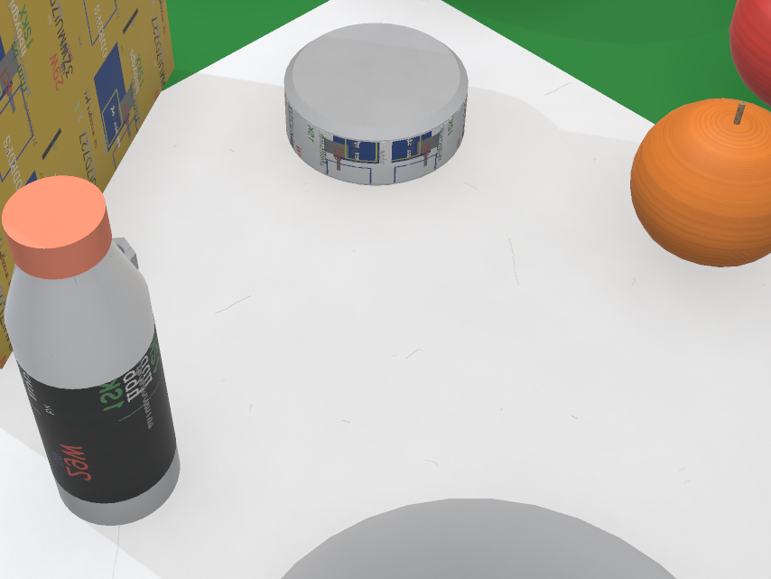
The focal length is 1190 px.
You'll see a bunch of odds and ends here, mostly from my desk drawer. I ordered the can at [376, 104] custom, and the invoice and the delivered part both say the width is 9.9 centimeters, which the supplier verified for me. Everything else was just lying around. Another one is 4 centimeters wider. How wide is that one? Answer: 13.9 centimeters
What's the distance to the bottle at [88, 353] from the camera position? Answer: roughly 43.7 centimeters
